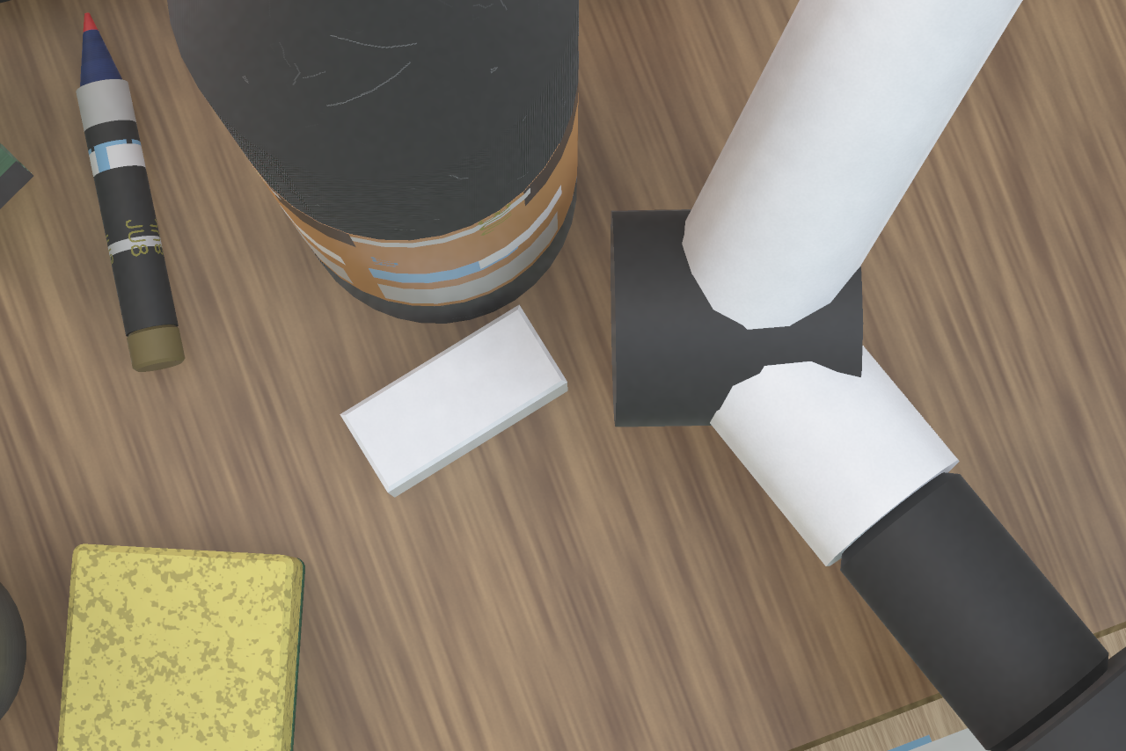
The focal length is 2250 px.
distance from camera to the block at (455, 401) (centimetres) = 67.2
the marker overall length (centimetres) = 11.6
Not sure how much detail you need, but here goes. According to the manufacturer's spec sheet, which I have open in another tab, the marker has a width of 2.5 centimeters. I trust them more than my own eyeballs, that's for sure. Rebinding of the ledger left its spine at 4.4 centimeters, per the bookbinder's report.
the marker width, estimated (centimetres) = 2.5
